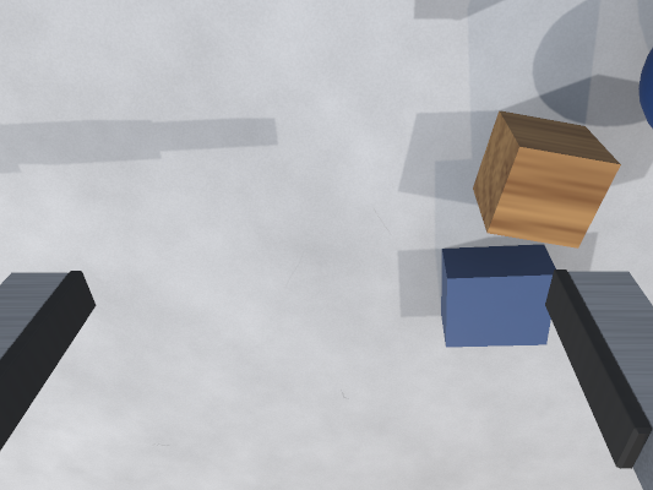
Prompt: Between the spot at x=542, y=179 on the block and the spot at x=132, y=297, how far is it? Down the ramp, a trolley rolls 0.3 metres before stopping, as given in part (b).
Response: 0.177 metres

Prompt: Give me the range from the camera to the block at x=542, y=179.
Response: 0.143 metres

